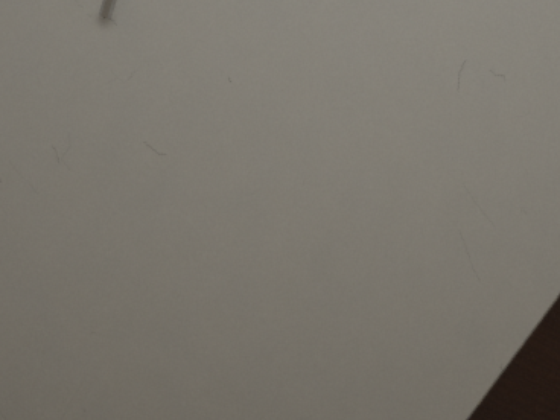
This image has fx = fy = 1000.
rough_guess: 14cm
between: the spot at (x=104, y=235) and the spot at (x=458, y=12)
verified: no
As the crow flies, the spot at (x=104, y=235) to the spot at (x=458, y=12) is 17cm.
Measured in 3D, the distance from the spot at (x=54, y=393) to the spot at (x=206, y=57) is 17cm.
